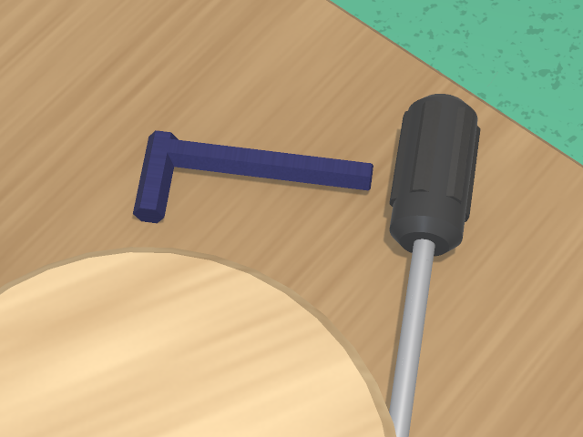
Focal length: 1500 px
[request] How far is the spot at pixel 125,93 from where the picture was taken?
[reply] Approximately 412 mm
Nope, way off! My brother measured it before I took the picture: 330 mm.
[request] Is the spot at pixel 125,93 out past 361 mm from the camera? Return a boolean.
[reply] False
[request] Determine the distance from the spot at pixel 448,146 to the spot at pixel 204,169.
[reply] Approximately 52 mm
